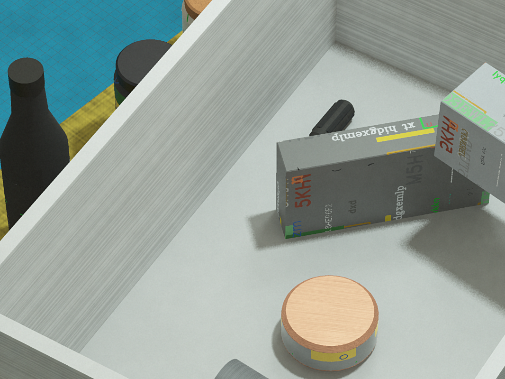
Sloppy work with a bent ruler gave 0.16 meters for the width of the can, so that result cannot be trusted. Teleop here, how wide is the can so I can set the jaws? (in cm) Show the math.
Distance from the camera ≈ 214.7 cm
Edge pixels: (281, 320), (377, 326)
Size in the image = √((377 - 281)² + (326 - 320)²) = 96 px
Focal length ≈ 2470 px
Actual size = distance from the camera × size in the image / focal length = 214.7 × 96 / 2470 = 8.3 cm
